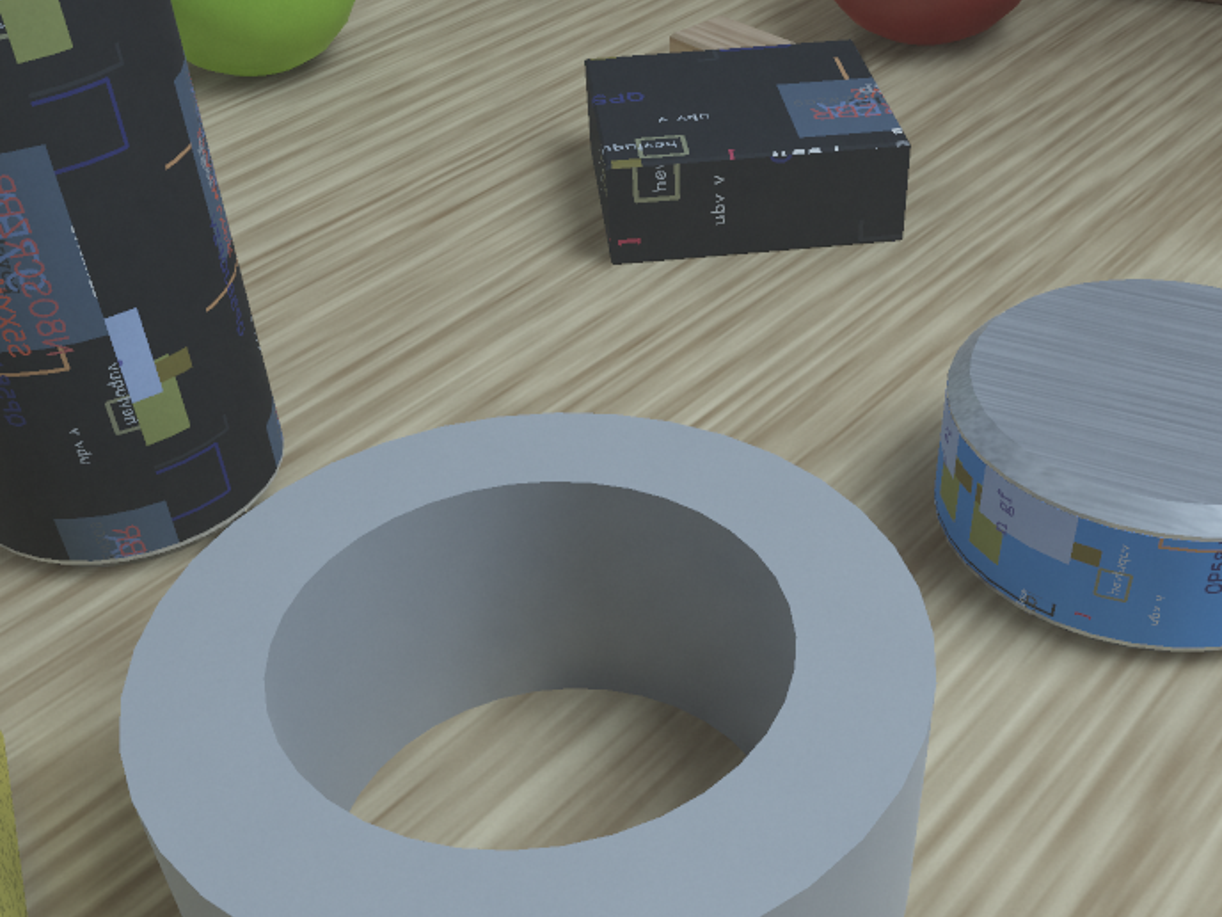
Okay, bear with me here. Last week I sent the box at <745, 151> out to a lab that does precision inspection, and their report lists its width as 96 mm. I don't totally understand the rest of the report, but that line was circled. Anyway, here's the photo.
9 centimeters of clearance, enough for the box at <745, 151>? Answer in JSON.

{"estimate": false}

